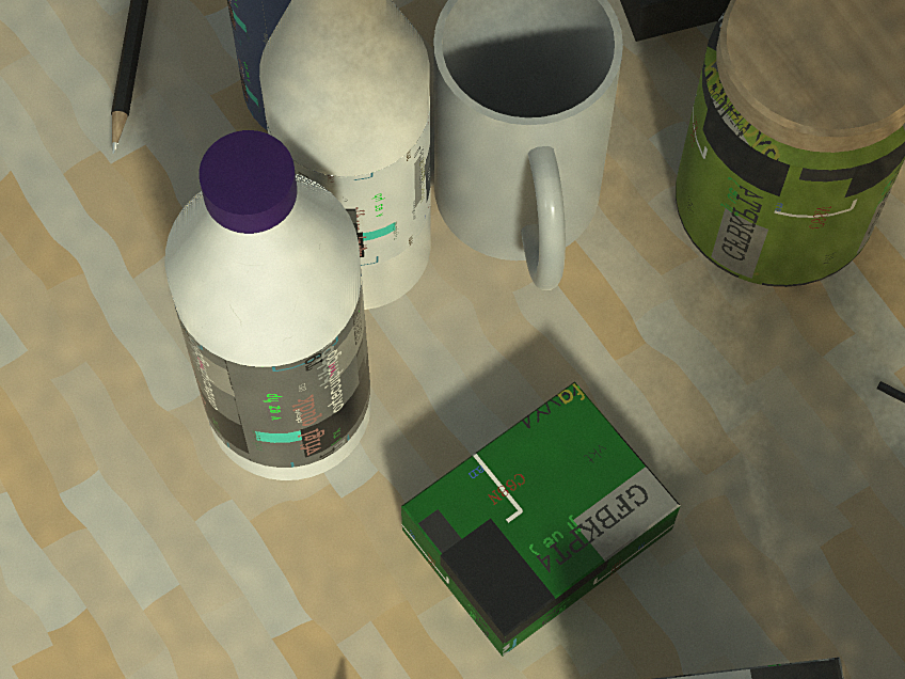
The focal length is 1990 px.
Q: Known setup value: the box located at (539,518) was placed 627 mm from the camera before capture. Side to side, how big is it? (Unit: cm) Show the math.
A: Depth ≈ 62.7 cm (as stated)
Endpoints: (446, 585), (630, 447)
Size in pixels = √((630 − 446)² + (585 − 447)²) = 230 px
Actual size = depth × size in pixels / focal length = 62.7 × 230 / 1990 = 7.2 cm
